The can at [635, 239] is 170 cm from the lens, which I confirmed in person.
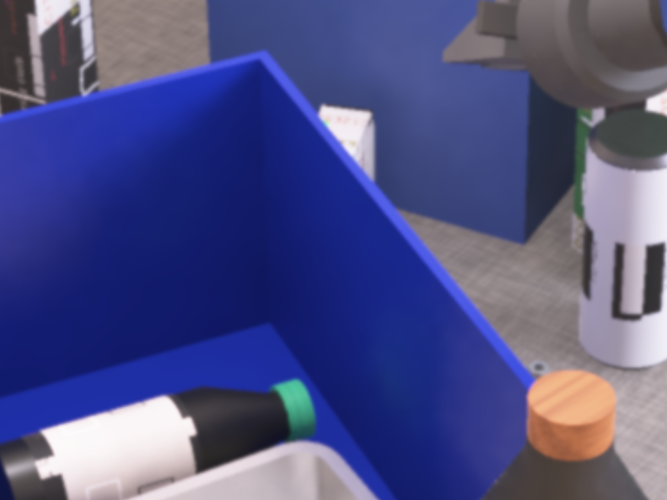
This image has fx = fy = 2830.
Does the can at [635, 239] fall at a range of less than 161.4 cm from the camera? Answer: No.
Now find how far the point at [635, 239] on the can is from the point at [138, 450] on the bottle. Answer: 32.6 cm.
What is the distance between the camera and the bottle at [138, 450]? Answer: 162.2 cm.
